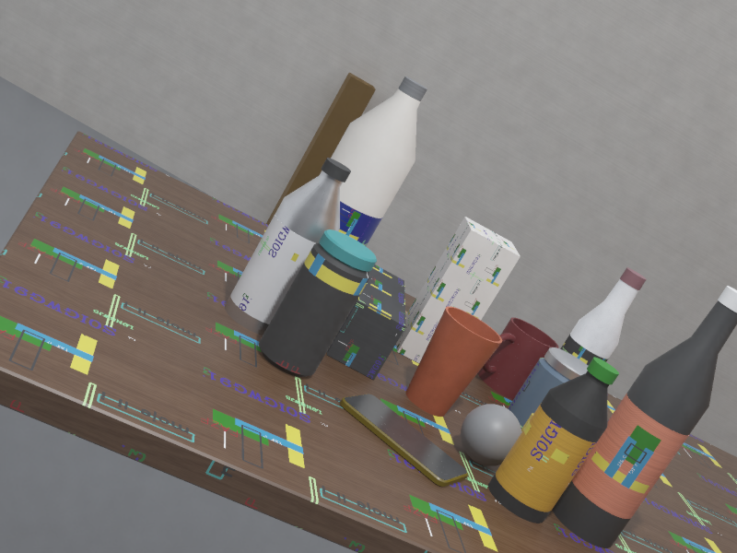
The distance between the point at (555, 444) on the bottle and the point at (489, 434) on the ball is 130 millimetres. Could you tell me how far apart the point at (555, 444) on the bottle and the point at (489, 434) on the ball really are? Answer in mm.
Based on your figure, 130 millimetres.
